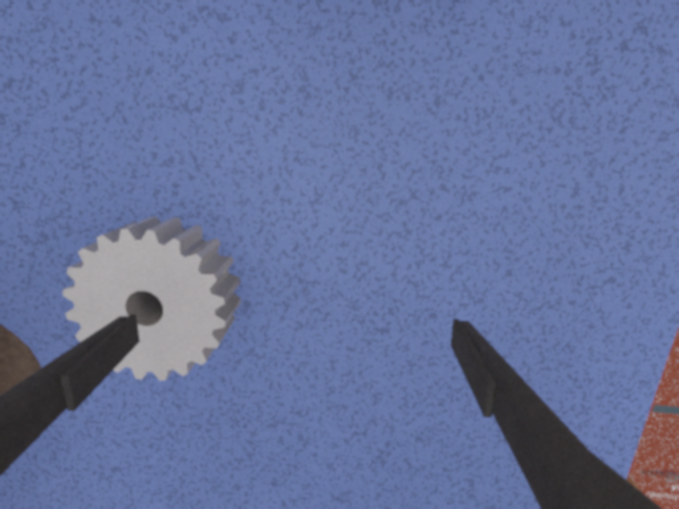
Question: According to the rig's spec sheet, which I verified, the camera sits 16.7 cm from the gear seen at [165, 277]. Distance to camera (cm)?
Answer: 16.7

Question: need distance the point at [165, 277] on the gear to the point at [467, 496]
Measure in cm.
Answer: 18.5

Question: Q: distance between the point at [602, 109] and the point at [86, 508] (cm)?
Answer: 31.4

